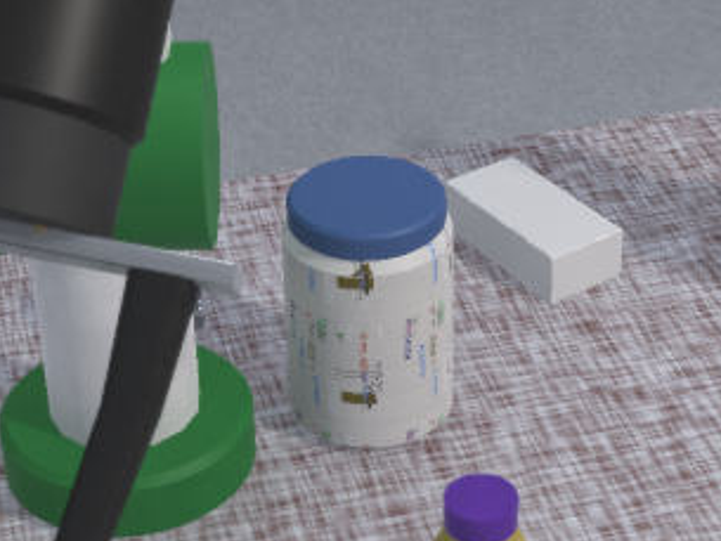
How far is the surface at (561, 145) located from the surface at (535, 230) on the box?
151 millimetres.
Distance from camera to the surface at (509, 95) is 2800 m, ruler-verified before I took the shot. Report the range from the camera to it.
About 2756 millimetres, going by the photo. Is 2800 m a typo?
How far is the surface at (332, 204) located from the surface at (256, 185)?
268 millimetres.
